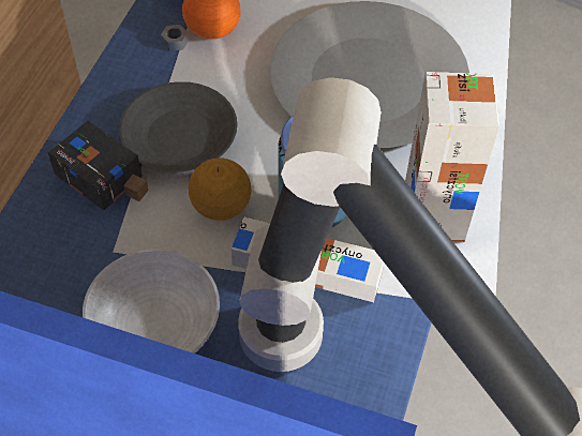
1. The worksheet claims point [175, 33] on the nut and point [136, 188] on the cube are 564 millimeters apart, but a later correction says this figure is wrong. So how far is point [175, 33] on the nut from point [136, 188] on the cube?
Around 275 millimeters
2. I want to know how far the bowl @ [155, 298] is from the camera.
Around 1063 millimeters
